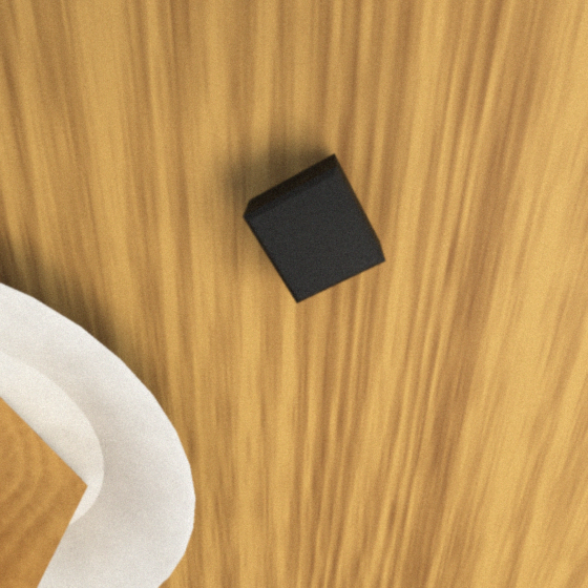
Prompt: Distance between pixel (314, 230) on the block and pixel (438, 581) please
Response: ~17.2 cm

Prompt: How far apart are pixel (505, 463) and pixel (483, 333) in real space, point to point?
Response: ~5.7 cm

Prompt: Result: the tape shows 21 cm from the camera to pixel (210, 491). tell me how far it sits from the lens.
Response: 21 cm

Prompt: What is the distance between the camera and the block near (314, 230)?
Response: ~13.9 cm

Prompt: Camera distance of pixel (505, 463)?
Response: ~19.7 cm

